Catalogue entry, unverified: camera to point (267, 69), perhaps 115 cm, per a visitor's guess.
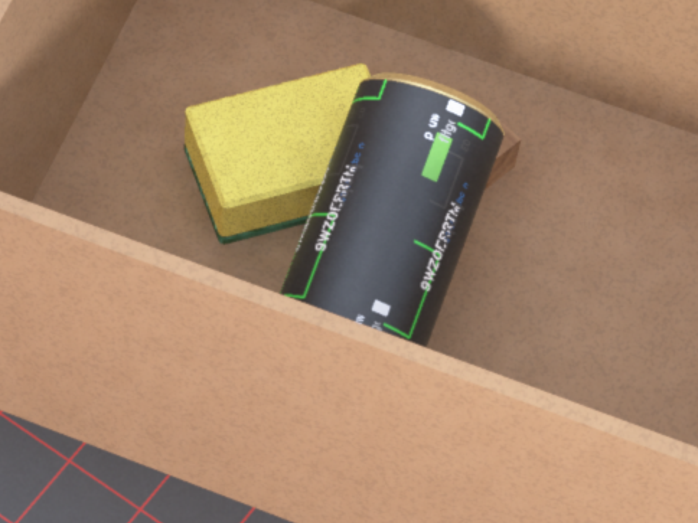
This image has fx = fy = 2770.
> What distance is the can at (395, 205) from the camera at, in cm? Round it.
Roughly 115 cm.
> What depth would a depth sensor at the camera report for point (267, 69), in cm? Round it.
Roughly 128 cm.
